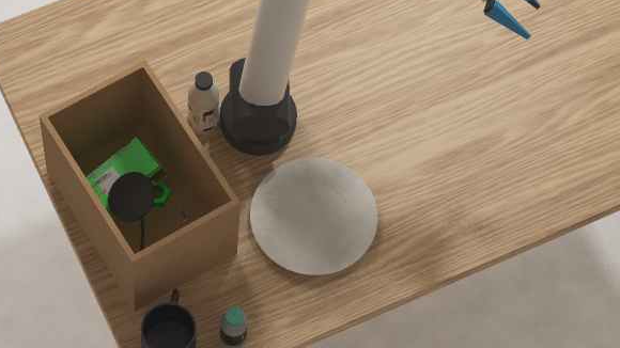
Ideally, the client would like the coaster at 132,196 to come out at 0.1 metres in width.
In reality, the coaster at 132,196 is 0.08 metres wide.
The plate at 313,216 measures 0.22 metres across.
